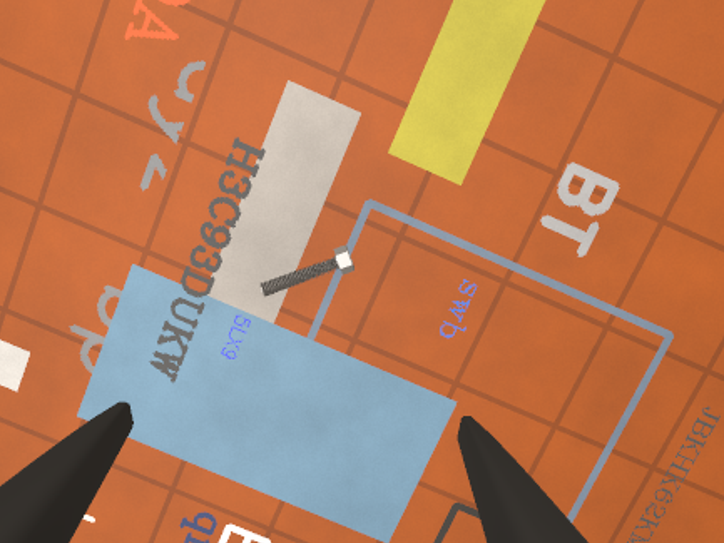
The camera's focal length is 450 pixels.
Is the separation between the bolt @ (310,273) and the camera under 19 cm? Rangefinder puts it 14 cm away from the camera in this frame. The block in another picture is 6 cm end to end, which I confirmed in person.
Yes
